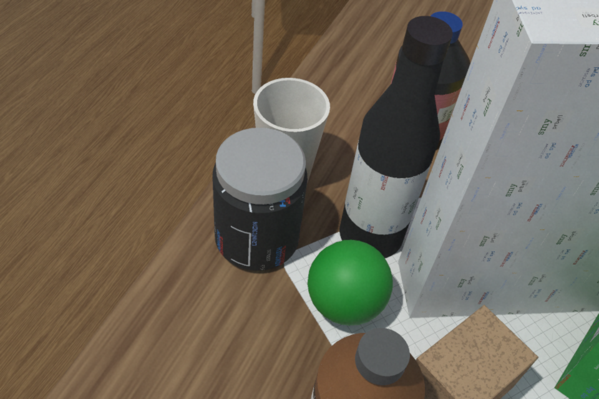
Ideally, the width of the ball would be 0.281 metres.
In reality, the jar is 0.072 metres wide.
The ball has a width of 0.066 metres.
